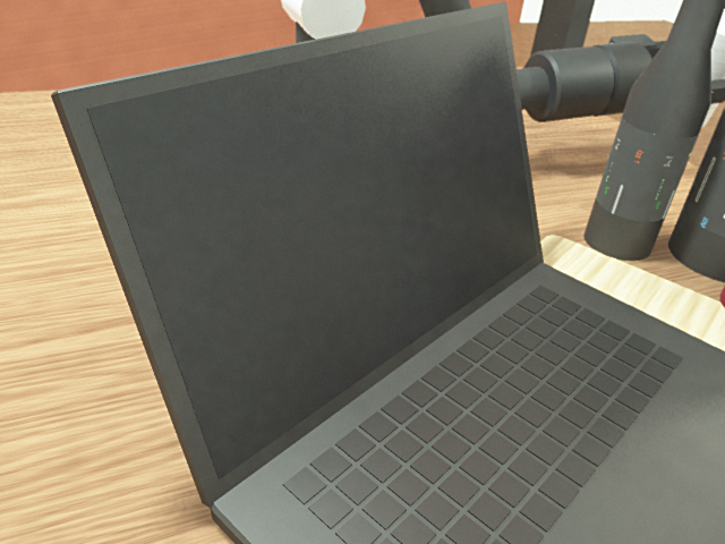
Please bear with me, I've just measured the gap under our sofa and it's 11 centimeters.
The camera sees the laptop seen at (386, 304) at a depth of 39.1 centimeters.
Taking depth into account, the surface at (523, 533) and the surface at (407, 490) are 6.1 centimeters apart.
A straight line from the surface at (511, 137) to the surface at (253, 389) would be 27.6 centimeters long.
